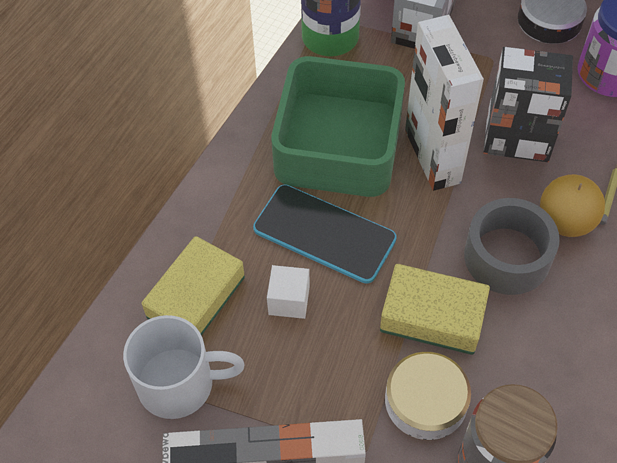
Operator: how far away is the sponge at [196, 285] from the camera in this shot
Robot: 100.9 centimetres
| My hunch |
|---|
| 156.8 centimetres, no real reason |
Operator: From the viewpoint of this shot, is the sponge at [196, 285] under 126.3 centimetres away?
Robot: yes
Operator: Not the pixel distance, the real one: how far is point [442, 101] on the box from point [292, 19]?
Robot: 133.9 centimetres
